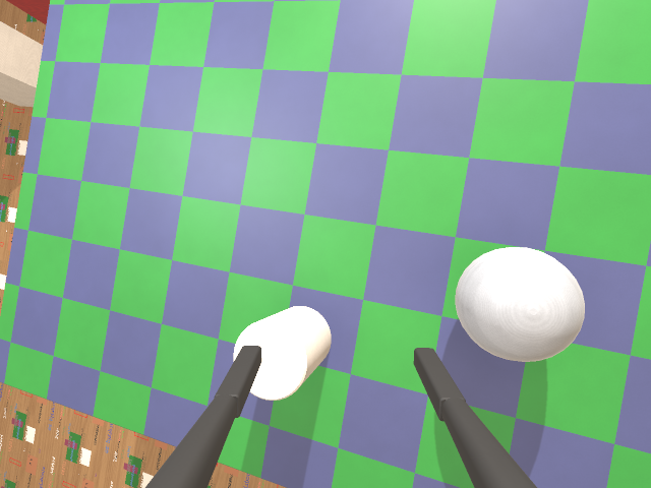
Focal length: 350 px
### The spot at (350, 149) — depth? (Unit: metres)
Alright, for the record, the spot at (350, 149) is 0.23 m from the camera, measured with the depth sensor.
0.23 m

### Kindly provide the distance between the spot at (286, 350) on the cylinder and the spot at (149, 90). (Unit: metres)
0.231 m

